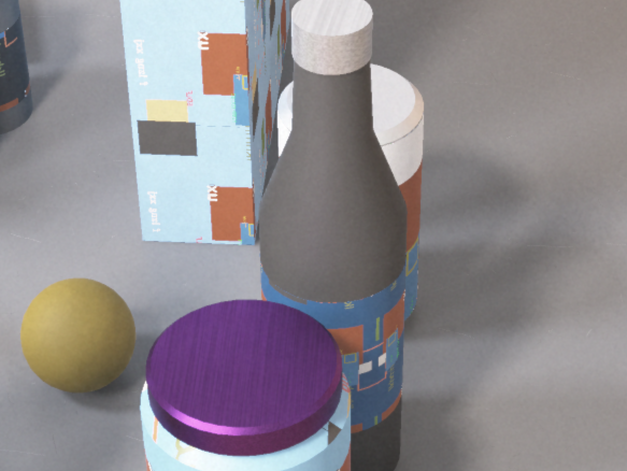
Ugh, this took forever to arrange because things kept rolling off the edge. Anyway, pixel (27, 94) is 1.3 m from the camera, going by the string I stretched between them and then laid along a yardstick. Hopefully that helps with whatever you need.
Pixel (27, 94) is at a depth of 1.3 m.
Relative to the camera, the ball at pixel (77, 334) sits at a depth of 1.044 m.
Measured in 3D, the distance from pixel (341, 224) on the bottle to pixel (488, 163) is 0.379 m.
